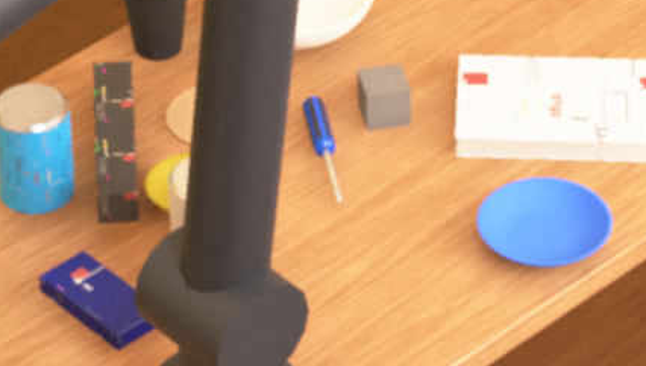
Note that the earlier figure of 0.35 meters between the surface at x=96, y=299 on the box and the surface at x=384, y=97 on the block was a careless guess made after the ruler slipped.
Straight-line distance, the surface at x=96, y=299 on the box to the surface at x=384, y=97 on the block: 0.39 meters.
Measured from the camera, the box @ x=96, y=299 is 3.56 meters away.
